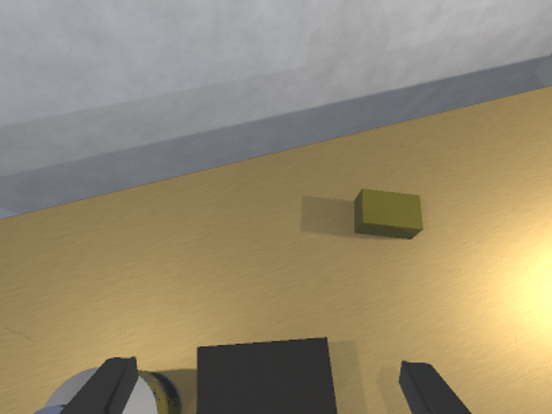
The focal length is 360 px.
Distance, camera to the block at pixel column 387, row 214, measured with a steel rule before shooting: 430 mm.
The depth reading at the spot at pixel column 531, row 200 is 497 mm.
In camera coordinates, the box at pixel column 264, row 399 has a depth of 287 mm.
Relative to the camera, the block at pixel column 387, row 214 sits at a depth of 430 mm.
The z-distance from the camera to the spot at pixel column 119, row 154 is 766 mm.
